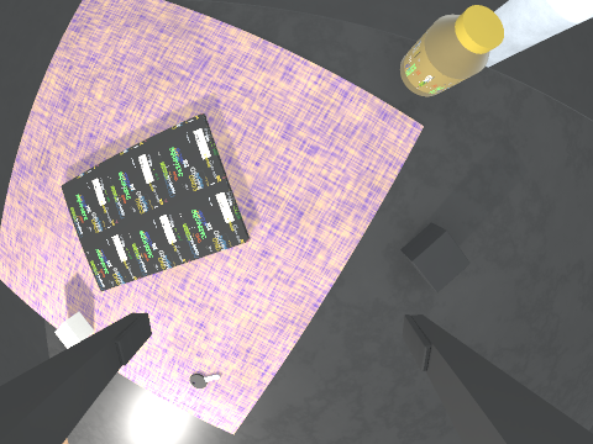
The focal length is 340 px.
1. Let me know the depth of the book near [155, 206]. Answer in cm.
30.1 cm
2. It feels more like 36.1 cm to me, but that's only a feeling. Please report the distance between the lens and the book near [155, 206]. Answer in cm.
30.1 cm
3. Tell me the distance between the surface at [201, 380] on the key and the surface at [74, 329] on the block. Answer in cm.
16 cm
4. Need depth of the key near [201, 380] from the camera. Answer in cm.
34 cm
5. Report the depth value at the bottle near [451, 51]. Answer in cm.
18.5 cm
